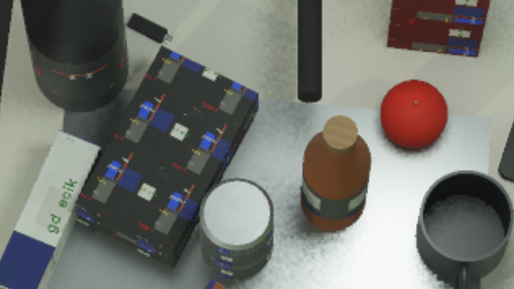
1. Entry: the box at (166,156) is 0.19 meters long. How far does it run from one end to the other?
0.19 meters
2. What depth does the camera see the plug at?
3.61 meters
